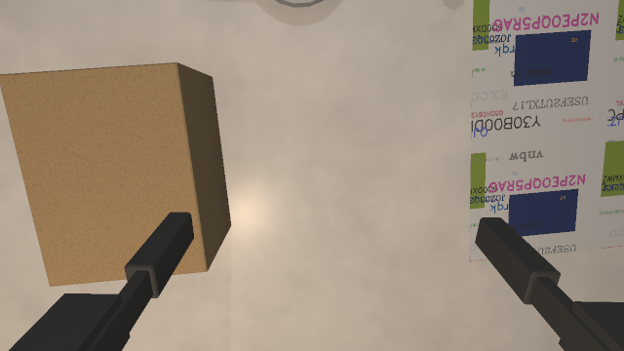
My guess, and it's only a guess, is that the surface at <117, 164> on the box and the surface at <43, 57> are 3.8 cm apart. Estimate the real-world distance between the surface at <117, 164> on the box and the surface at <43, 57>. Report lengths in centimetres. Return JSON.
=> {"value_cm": 14.2}
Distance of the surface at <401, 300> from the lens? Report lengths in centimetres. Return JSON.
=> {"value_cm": 31.5}
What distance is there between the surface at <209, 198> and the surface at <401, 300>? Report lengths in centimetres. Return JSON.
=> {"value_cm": 20.3}
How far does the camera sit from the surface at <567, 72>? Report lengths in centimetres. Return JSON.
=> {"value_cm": 28.3}
